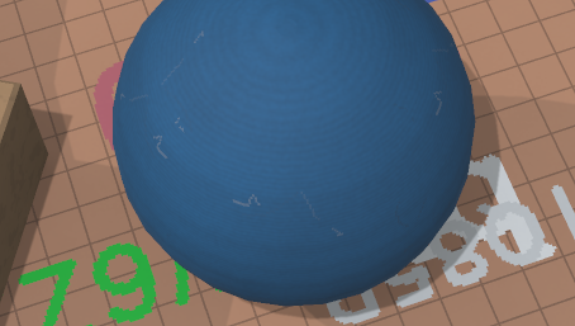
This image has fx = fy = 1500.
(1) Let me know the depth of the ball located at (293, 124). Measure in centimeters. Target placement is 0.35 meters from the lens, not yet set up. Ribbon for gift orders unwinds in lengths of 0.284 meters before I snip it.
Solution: ~22.3 centimeters.
